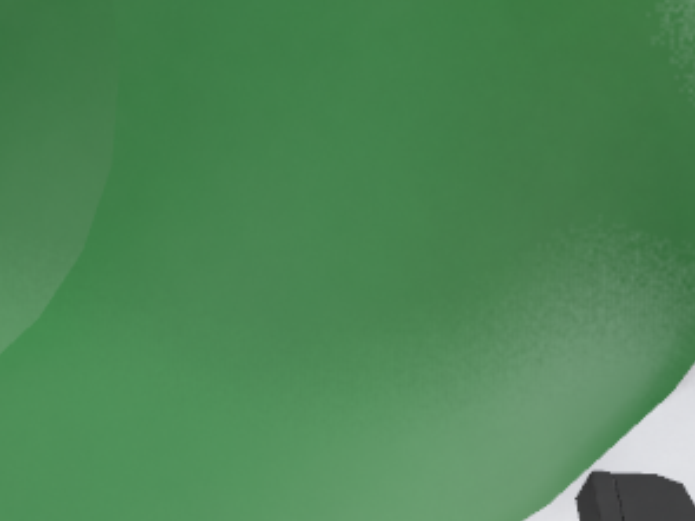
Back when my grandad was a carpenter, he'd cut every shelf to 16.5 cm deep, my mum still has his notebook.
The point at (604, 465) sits 13.4 cm from the camera.
